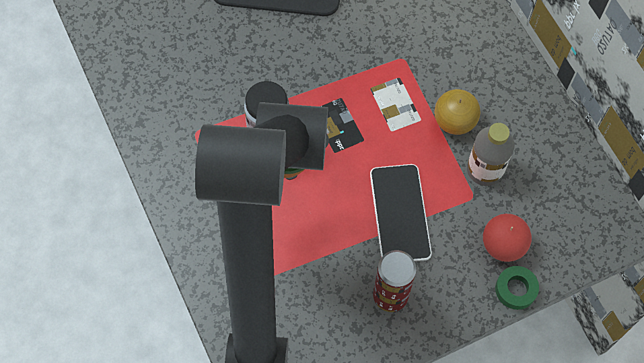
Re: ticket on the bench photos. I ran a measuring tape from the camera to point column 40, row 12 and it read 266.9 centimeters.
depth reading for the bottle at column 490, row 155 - 149.2 centimeters
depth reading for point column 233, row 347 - 130.2 centimeters
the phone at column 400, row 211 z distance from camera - 155.2 centimeters
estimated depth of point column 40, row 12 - 266.9 centimeters
